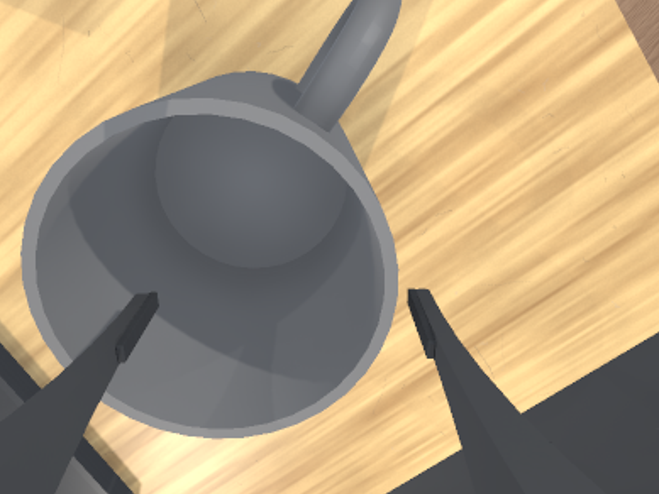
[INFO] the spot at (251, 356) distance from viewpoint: 15.5 cm.
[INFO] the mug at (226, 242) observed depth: 21.1 cm.
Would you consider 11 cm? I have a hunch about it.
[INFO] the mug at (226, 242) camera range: 21.1 cm.
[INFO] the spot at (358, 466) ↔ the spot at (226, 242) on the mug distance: 13.7 cm.
